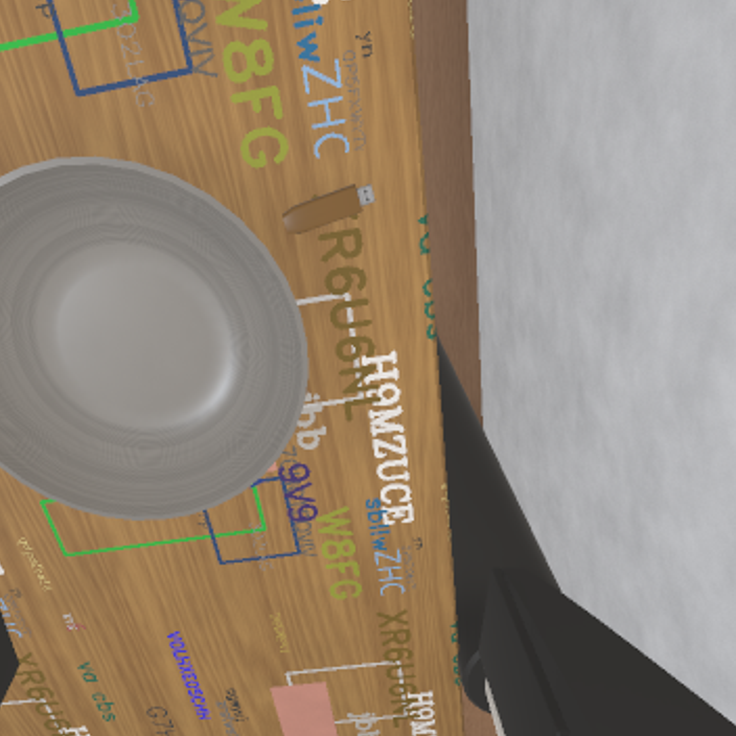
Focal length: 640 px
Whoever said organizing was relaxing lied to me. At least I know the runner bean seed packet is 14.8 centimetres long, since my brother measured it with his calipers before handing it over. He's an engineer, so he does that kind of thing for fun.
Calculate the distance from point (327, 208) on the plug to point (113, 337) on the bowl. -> Roughly 12.9 centimetres.
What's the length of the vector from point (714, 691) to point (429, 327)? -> Roughly 30.8 centimetres.
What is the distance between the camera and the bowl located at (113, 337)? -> Roughly 33 centimetres.
